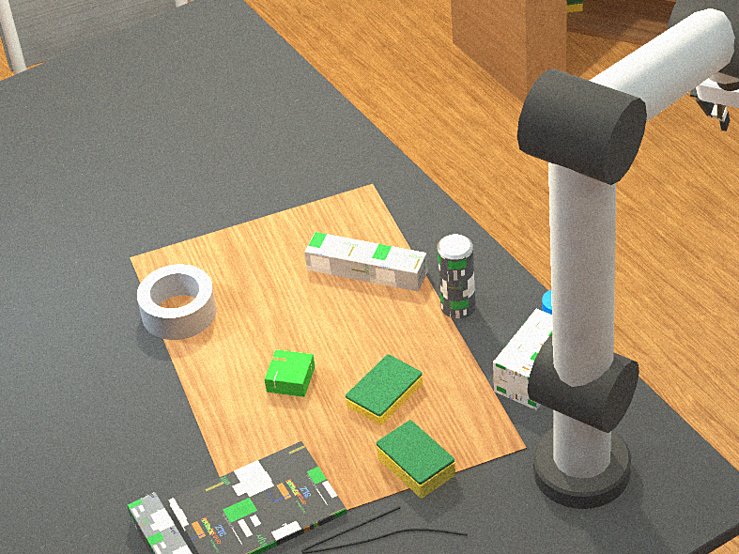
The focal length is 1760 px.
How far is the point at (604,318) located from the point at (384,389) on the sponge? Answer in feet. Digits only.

1.5

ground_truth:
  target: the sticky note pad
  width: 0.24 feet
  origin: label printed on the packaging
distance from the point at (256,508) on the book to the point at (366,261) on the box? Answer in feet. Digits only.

1.6

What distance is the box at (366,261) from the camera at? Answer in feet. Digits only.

8.9

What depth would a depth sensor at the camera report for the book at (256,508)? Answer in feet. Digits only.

8

